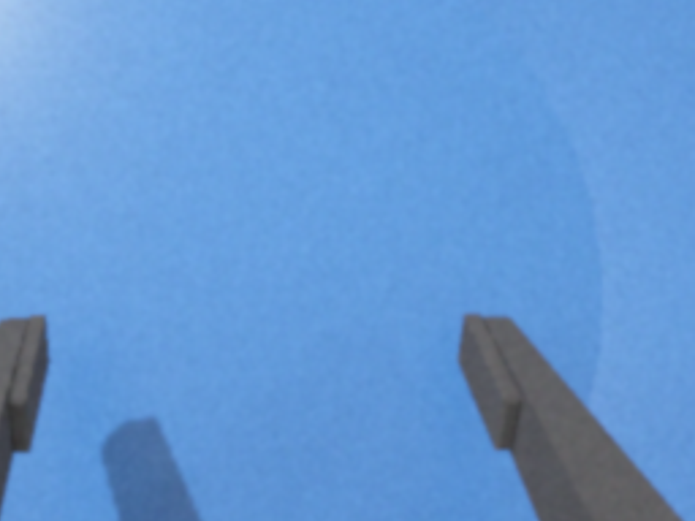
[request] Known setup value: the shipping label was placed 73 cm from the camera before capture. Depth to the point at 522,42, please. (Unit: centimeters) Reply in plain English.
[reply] It's 16.7 cm away.
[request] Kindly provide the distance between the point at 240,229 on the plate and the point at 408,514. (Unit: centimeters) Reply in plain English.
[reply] Estimated: 5.2 cm.
